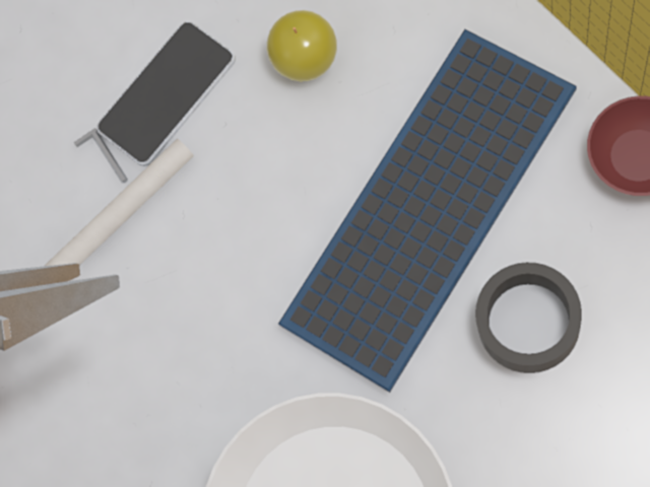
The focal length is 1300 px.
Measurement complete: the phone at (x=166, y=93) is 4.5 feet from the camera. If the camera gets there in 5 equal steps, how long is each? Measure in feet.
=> 0.9 feet
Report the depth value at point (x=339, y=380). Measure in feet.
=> 4.2 feet
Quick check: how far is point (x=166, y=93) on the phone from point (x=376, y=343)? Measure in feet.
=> 1.2 feet
